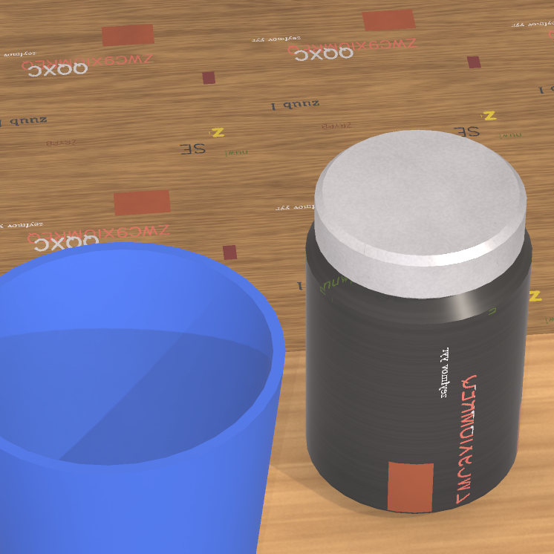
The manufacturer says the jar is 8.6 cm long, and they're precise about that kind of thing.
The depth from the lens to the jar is 55.4 cm.
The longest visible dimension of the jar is 8.6 cm.
